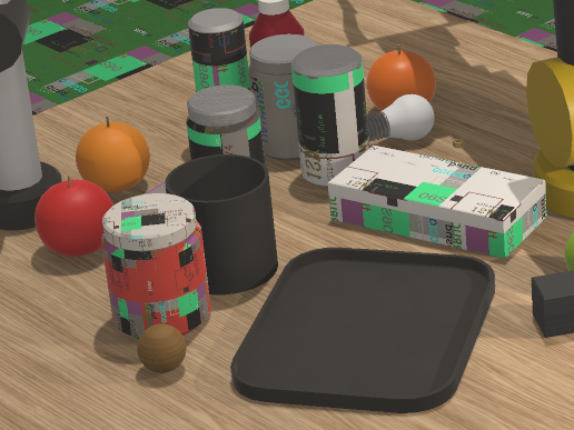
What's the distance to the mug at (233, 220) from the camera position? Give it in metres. 1.84 m.
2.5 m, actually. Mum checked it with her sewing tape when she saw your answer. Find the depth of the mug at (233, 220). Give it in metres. 2.5 m.
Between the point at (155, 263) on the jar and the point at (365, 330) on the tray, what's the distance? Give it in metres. 0.25 m.
